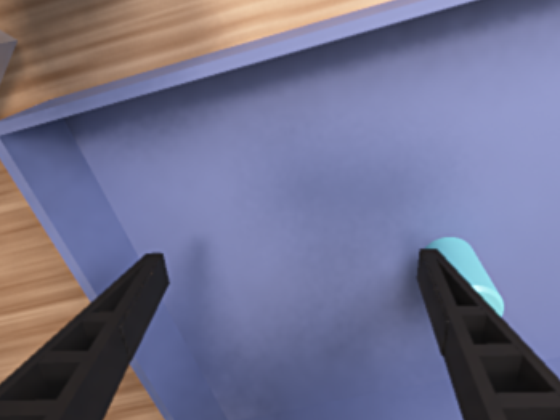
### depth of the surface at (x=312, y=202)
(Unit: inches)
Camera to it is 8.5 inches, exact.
8.5 inches

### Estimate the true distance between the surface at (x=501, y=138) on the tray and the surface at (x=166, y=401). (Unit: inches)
8.9 inches

